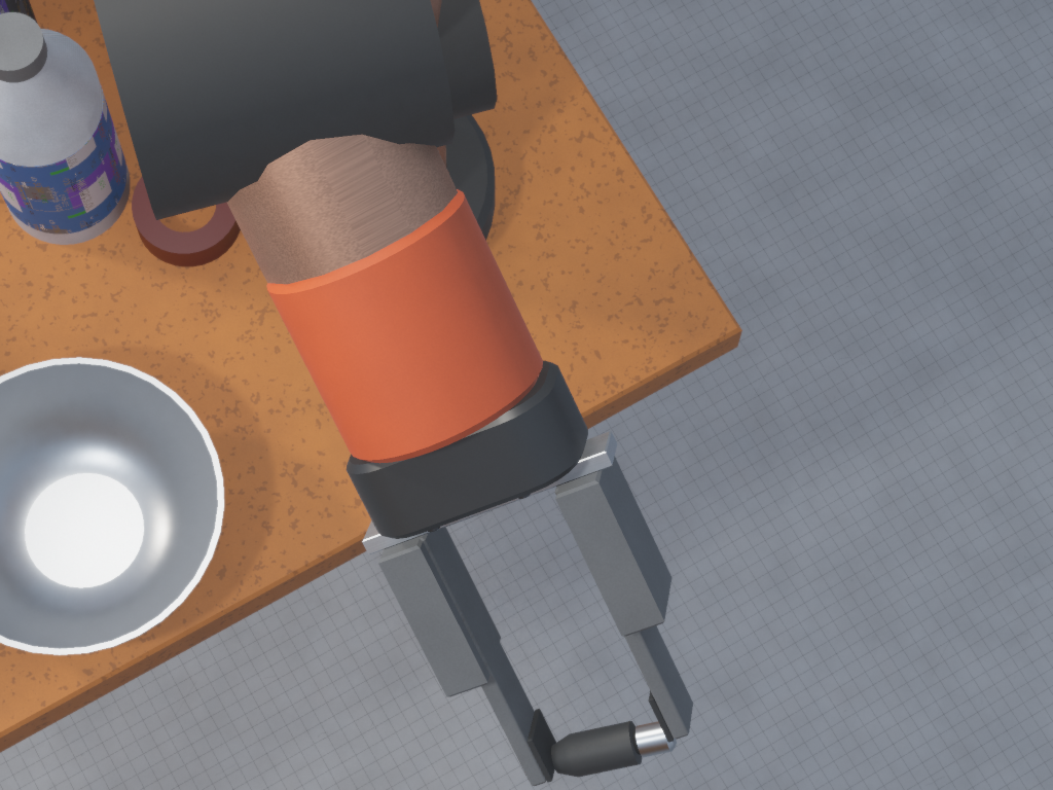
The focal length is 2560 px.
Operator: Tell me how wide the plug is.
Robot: approx. 1.6 cm
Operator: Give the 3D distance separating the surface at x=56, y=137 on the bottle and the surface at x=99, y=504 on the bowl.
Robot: approx. 19.1 cm
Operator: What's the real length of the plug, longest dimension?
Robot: approx. 4.2 cm
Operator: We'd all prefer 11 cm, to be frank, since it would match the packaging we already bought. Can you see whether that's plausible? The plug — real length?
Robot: approx. 4.2 cm
